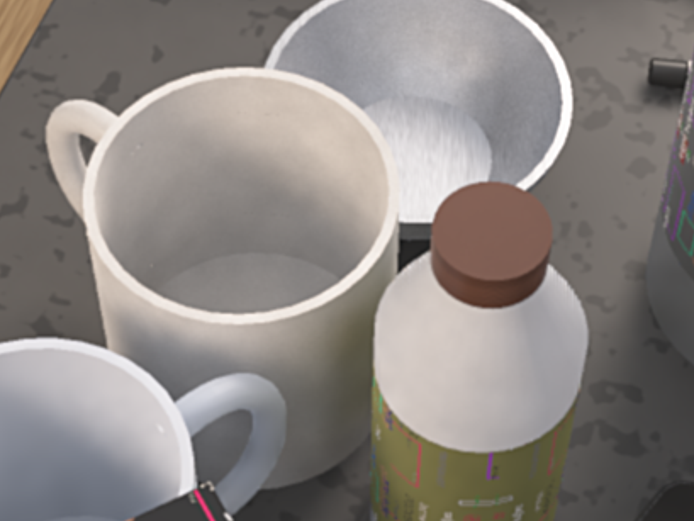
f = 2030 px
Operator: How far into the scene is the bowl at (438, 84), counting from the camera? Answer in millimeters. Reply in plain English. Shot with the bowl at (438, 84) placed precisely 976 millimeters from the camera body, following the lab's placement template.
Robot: The camera sees the bowl at (438, 84) at a depth of 976 millimeters.
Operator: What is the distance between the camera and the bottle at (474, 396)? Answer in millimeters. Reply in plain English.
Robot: The bottle at (474, 396) sits 710 millimeters from the camera.
